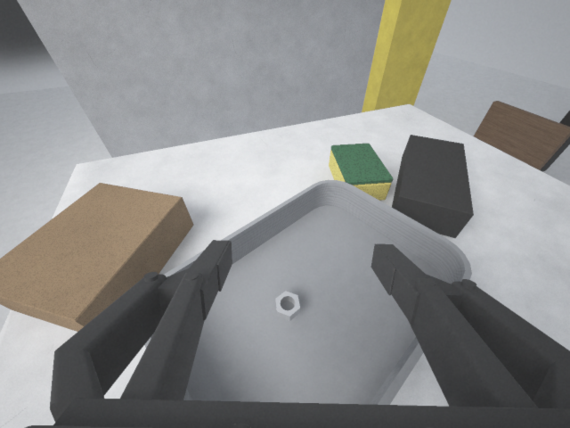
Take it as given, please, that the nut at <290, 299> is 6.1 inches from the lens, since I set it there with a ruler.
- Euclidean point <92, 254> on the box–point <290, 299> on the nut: 5 inches
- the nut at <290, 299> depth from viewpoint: 6.1 inches
